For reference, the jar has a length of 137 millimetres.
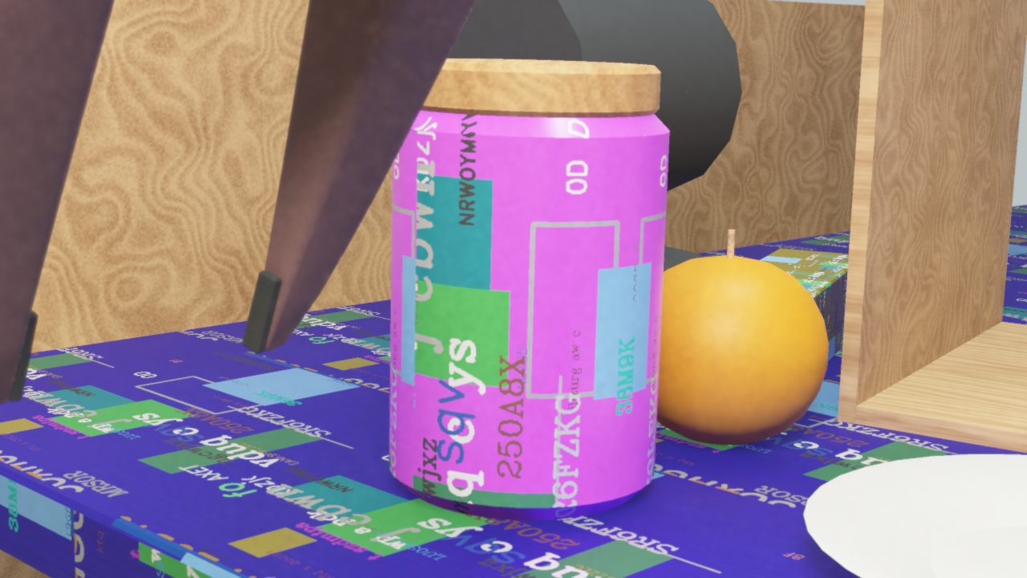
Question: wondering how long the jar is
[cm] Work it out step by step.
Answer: Physical size ≈ 13.7 cm (as stated)
There's nothing to calculate: the length is 13.7 cm.
